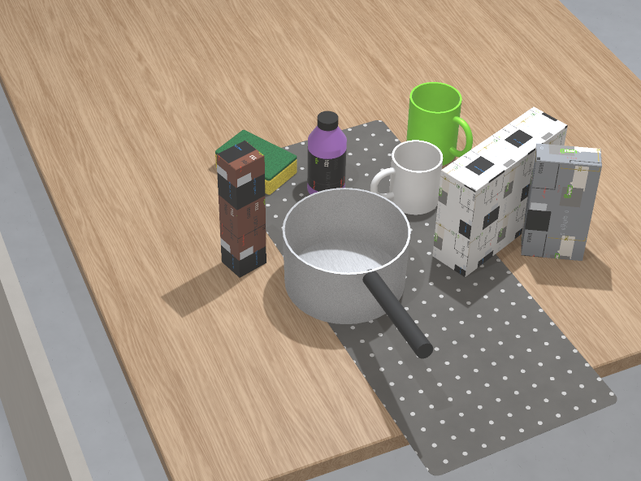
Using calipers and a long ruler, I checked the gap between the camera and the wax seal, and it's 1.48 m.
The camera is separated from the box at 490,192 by 1.72 m.
